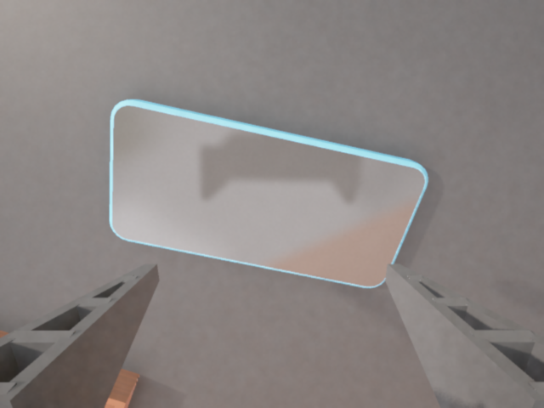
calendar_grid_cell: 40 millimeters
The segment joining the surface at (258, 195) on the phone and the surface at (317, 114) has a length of 44 millimeters.
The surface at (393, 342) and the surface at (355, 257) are 71 millimeters apart.
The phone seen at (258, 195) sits 141 millimeters from the camera.
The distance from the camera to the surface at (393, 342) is 183 millimeters.
